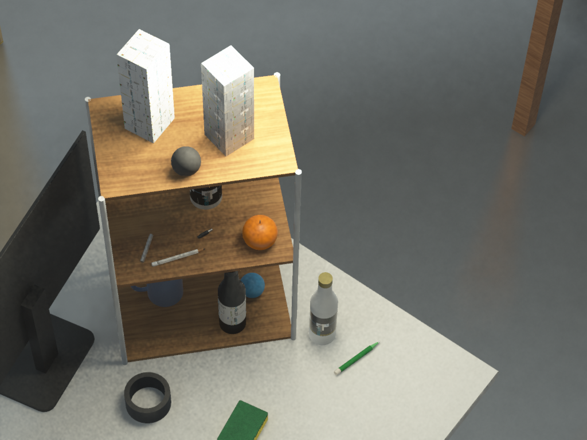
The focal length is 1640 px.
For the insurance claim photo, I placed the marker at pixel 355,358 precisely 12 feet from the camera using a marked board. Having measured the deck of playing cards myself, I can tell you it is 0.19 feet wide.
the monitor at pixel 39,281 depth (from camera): 11 feet
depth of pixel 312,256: 13 feet
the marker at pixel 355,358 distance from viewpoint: 12 feet
